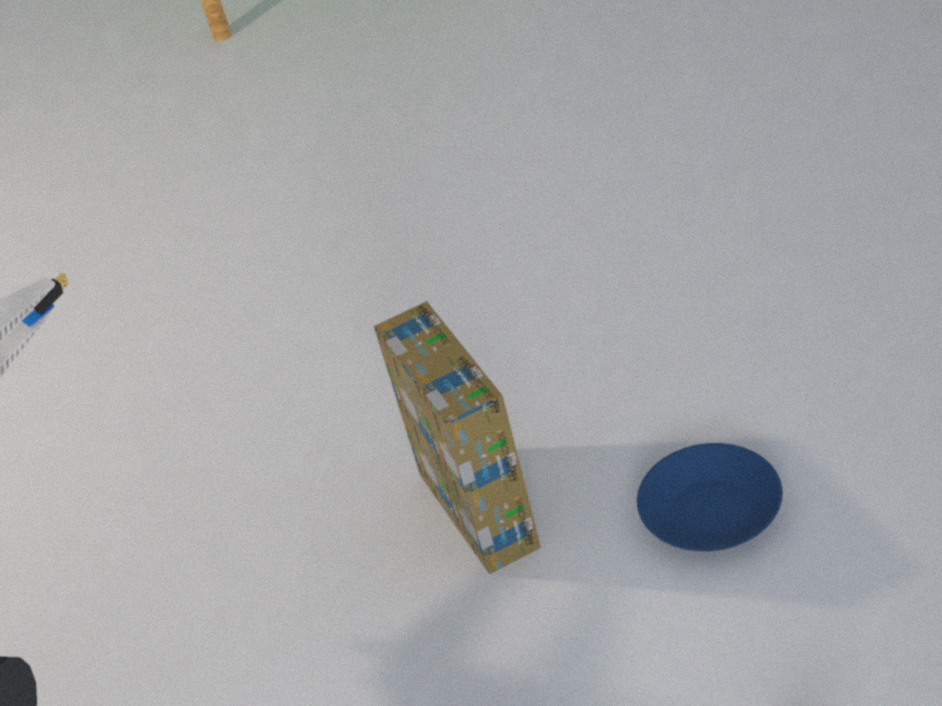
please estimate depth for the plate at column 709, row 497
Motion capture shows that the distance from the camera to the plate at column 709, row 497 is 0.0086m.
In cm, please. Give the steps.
0.0086m can't be right, so I'll go by the picture.
Real size ≈ 14.2 cm
Edge pixels: (637, 497), (782, 497)
Apparent size = 782 - 637 = 145 px
Focal length ≈ 1690 px
Depth = focal length · real size / apparent size = 1690 · 14.2 / 145 = 165.5 cm
